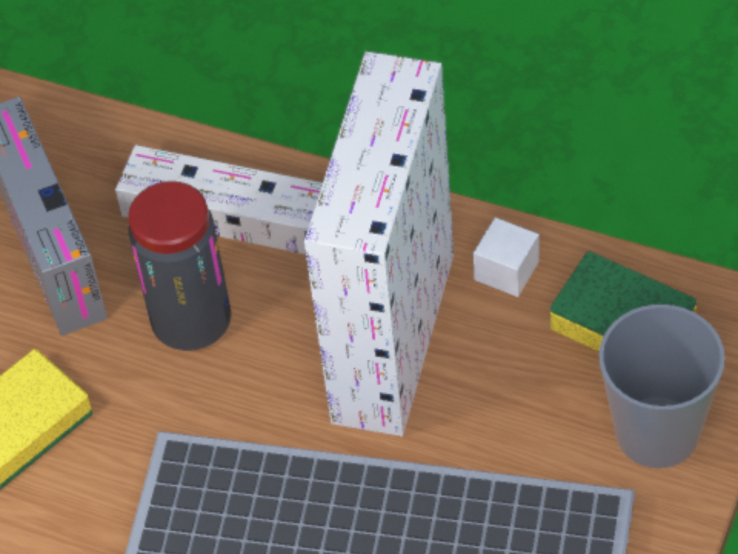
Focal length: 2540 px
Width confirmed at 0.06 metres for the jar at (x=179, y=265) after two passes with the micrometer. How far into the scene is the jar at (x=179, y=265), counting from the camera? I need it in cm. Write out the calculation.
Physical size = 6.0 cm (as stated)
Endpoints: (138, 274), (221, 257)
Apparent size = √((221 - 138)² + (274 - 257)²) = 85 px
Depth = focal length · physical size / apparent size = 2540 · 6.0 / 85 = 179.3 cm
